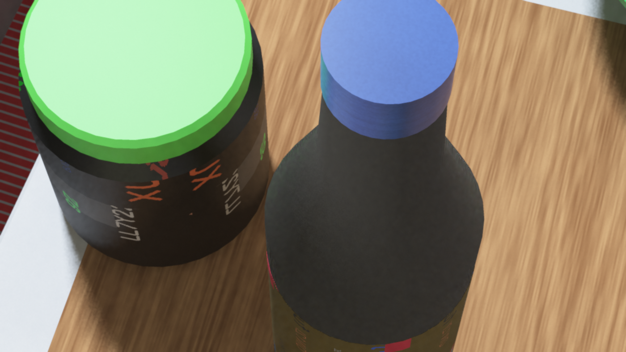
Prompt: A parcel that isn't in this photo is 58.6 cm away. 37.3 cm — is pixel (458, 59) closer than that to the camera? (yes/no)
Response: no

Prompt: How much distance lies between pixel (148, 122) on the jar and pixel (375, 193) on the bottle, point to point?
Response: 12.5 cm

